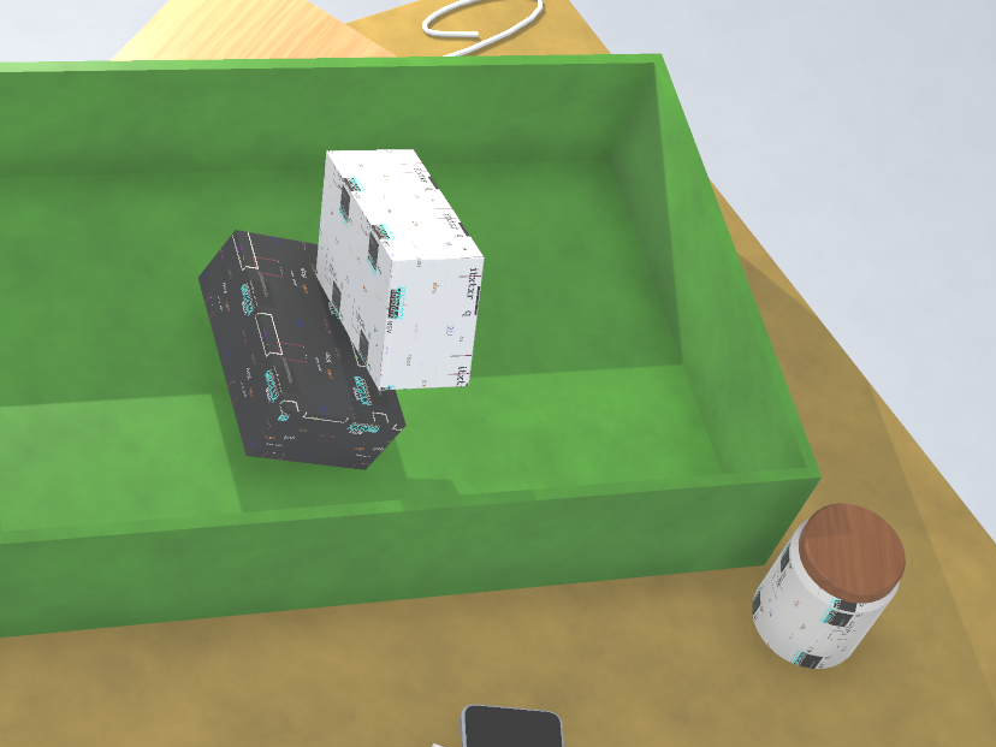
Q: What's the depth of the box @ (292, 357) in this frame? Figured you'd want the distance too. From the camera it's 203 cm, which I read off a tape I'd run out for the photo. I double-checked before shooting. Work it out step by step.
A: Depth ≈ 203.0 cm (as stated)
No estimate is needed, so the answer is 203.0 cm.
